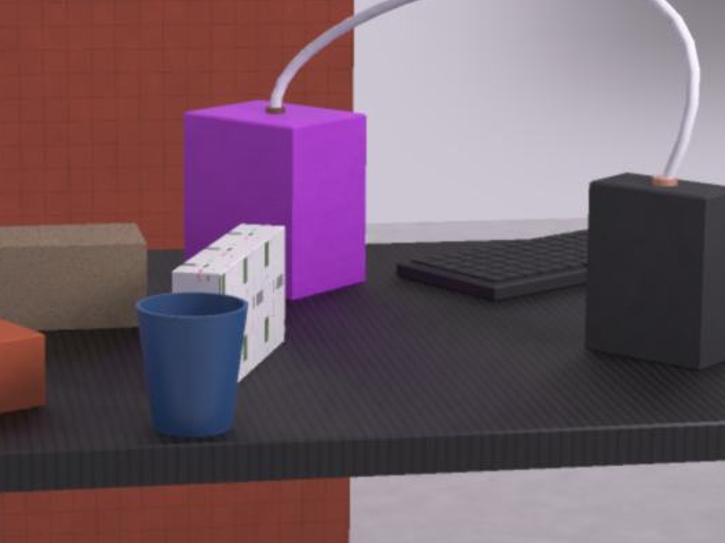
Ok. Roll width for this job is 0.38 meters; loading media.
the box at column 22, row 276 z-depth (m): 2.01
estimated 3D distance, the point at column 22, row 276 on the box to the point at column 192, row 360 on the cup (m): 0.35
